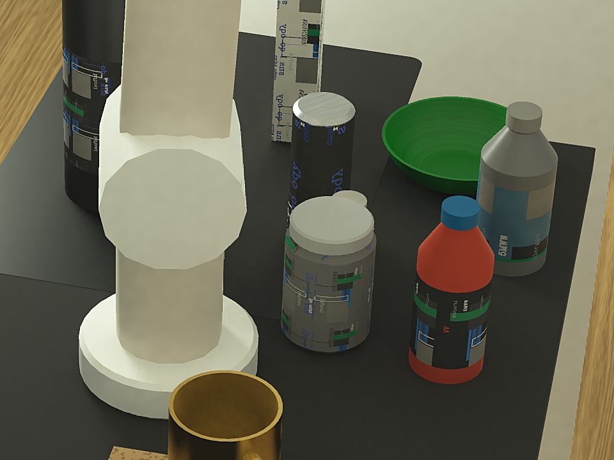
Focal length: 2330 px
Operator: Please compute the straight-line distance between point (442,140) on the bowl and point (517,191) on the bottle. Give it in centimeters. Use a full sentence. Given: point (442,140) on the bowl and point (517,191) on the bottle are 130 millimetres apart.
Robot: In the real scene, point (442,140) on the bowl and point (517,191) on the bottle are separated by 13cm, point to point.
